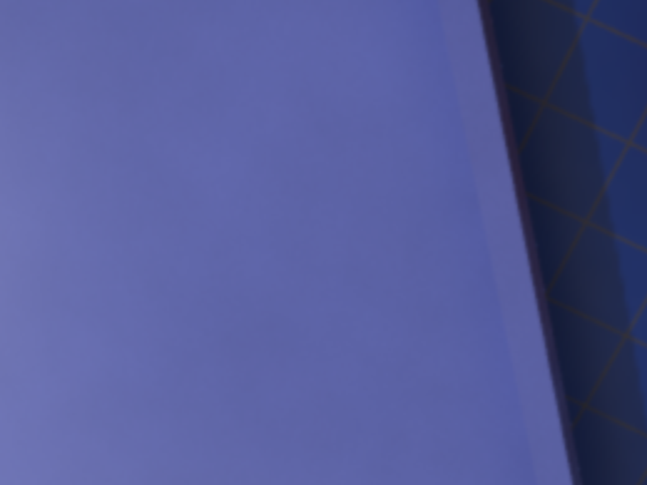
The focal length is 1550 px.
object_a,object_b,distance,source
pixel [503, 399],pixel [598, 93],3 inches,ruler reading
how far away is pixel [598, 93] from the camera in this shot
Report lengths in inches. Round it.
Approximately 14 inches.
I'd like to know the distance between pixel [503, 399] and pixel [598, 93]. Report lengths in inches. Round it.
3 inches.
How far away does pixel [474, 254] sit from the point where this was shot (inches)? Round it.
Approximately 14 inches.
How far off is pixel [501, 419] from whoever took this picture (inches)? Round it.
Approximately 15 inches.
